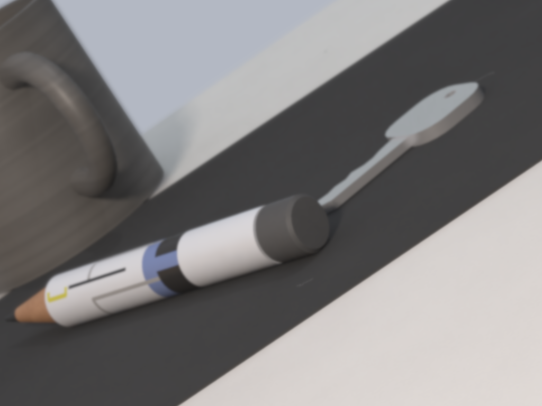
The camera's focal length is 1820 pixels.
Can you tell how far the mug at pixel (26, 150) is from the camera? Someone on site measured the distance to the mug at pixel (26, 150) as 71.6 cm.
71.6 cm.
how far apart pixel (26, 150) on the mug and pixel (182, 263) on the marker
15.8 cm.
